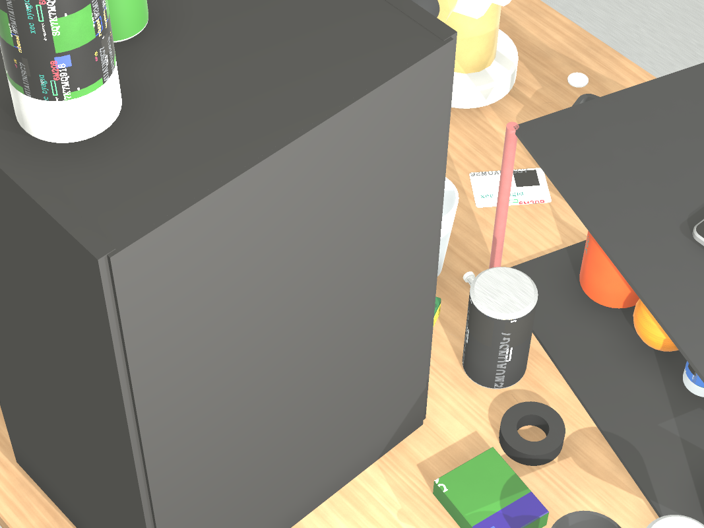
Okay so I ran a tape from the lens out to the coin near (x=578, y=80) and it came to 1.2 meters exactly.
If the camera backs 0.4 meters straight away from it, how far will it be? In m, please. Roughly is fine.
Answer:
1.6 meters
